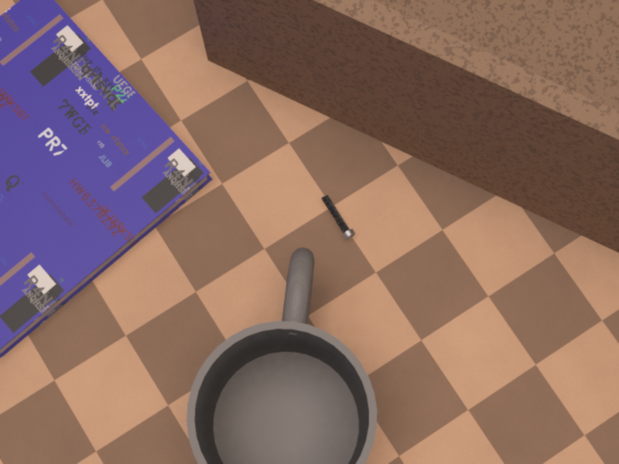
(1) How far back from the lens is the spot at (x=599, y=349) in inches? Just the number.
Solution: 18.8
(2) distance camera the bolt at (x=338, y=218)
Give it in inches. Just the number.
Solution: 19.1
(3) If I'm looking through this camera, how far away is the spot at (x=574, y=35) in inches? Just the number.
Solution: 20
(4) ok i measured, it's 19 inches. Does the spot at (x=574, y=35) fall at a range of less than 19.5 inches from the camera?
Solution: yes
